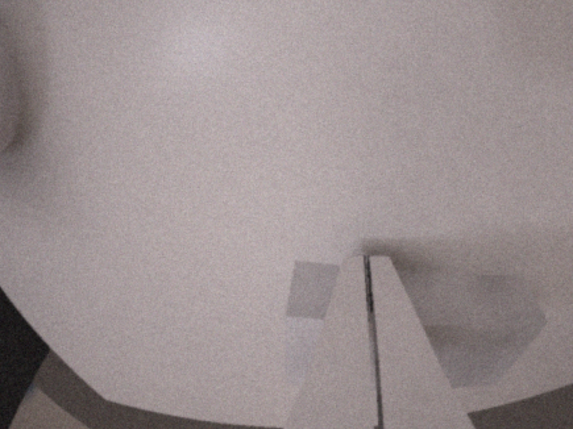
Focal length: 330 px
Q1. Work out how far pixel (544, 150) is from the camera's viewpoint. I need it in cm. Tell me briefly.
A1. Pixel (544, 150) has a depth from the camera of 9.1 centimetres.

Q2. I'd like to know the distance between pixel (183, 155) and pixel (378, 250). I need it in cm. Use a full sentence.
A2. Measured point to point, pixel (183, 155) and pixel (378, 250) are 8.4 centimetres apart.

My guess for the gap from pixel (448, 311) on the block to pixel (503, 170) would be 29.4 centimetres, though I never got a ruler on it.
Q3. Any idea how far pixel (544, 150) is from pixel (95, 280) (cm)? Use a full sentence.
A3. A string stretched from pixel (544, 150) to pixel (95, 280) would measure 23.1 centimetres.

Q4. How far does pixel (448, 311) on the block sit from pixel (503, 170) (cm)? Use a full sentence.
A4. A string stretched from pixel (448, 311) on the block to pixel (503, 170) would measure 5.8 centimetres.

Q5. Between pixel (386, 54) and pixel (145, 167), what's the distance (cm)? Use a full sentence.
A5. A straight line from pixel (386, 54) to pixel (145, 167) would be 9.7 centimetres long.

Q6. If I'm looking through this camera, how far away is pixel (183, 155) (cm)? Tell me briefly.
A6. The range from the camera to pixel (183, 155) is 11.6 centimetres.

